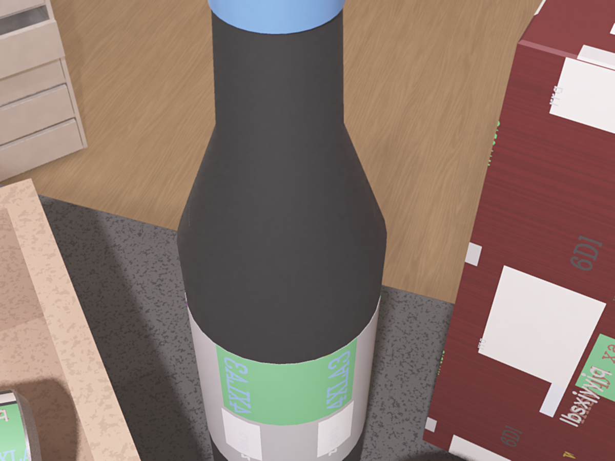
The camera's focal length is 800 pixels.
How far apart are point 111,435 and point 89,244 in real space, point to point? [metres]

0.171

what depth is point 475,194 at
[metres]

1.749

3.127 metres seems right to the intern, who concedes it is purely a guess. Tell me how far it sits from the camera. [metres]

1.749

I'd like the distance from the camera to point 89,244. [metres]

0.407

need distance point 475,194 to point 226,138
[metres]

1.608

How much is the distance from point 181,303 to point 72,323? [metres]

0.102

